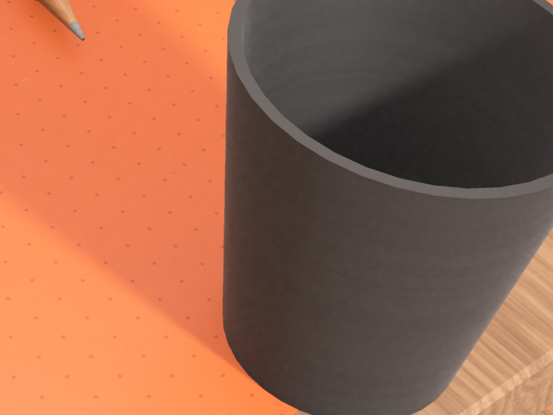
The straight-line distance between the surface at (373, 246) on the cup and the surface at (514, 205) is 0.031 m.
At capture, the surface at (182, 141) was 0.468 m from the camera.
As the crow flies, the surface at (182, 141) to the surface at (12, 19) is 0.067 m.
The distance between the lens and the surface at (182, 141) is 0.468 m.
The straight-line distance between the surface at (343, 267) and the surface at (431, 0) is 0.08 m.
